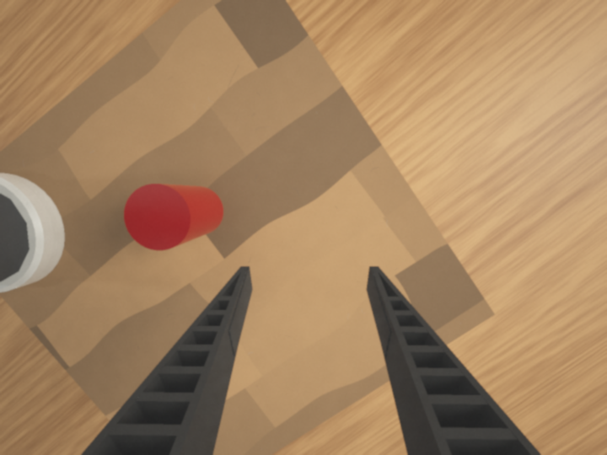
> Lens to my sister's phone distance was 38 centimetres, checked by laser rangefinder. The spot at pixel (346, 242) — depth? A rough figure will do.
21 centimetres
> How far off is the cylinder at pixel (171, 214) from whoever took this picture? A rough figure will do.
15 centimetres
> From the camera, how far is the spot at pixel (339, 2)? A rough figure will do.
19 centimetres
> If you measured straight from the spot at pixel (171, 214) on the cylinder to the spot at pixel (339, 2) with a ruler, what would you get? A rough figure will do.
19 centimetres
